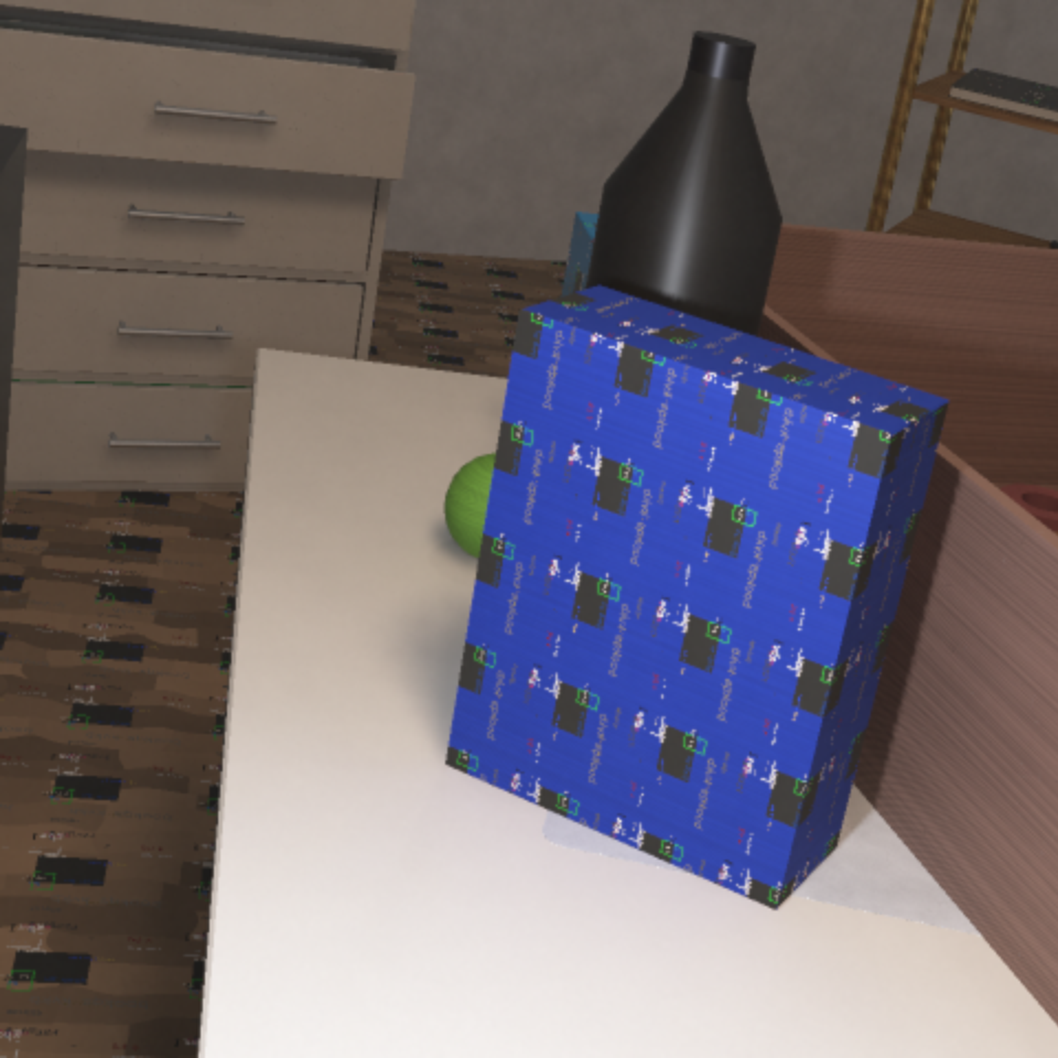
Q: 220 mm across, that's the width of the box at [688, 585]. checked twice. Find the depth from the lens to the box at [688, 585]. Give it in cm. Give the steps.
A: Physical size ≈ 22.0 cm, as given
Edges: (480, 545), (884, 647)
Size in pixels = √((884 - 480)² + (647 - 545)²) = 417 px
Focal length ≈ 1970 px
Distance = focal length · physical size / size in pixels = 1970 · 22.0 / 417 = 103.9 cm
